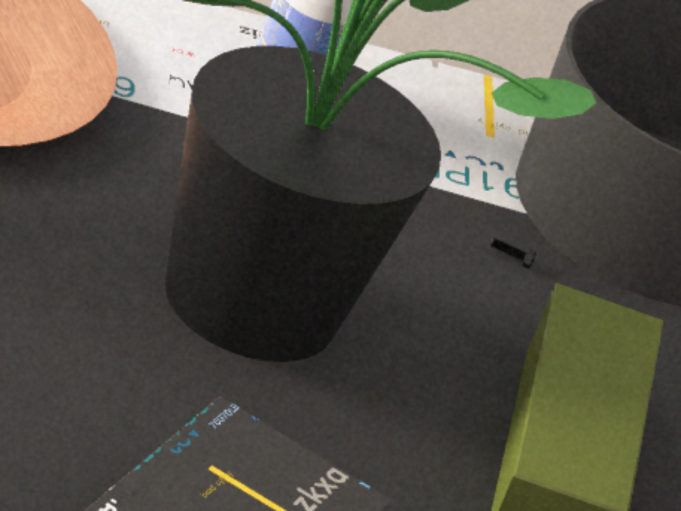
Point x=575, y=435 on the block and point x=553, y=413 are 0.02 m apart.
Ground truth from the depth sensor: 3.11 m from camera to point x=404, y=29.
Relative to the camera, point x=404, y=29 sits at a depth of 3.11 m.
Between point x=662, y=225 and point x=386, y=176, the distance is 0.25 m.
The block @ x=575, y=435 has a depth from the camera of 2.44 m.
